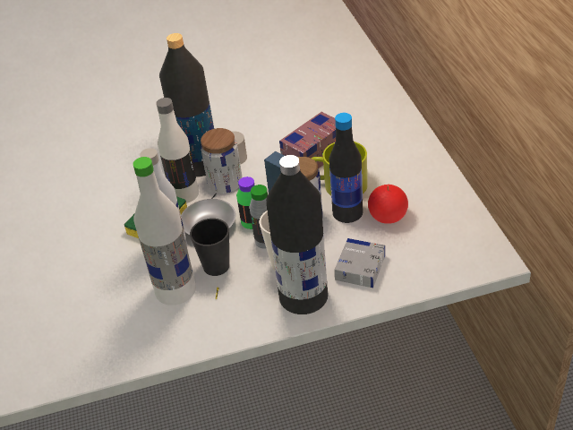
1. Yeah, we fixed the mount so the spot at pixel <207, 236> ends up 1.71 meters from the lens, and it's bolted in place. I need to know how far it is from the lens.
1.71 meters
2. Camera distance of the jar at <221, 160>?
1.82 meters
